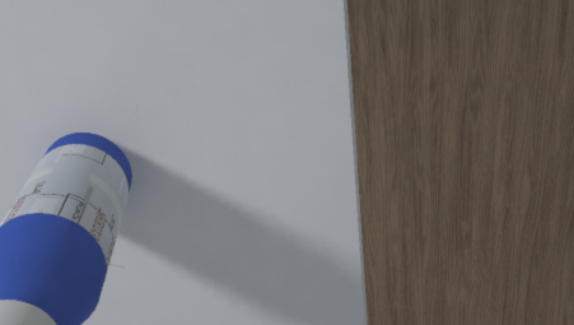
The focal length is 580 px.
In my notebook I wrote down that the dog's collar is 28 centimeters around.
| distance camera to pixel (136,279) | 31 centimeters. |
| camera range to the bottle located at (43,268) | 18 centimeters. |
